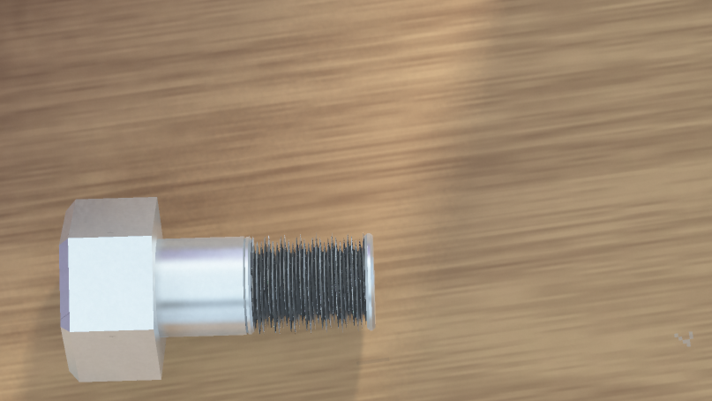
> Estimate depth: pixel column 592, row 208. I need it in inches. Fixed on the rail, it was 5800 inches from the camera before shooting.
That 5800 inches doesn't fit this picture. I'd estimate 20.2 inches.
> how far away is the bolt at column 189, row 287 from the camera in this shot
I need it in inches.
Roughly 19.4 inches from the viewpoint.
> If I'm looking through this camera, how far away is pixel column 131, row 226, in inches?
Maybe 19.4 inches.
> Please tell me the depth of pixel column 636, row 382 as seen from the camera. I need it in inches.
It's 20.1 inches away.
